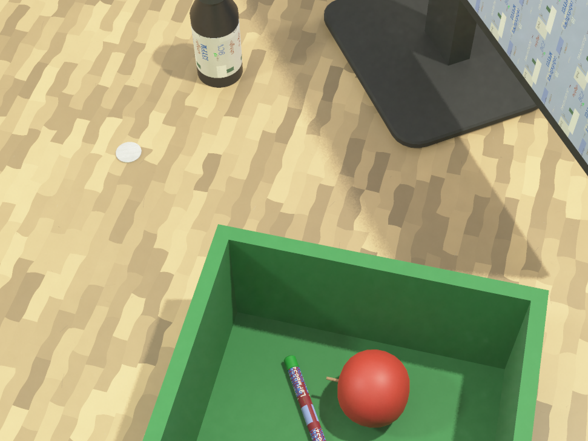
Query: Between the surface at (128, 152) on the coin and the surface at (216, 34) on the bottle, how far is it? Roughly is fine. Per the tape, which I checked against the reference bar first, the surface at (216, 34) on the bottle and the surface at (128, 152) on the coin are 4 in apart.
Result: 4 in
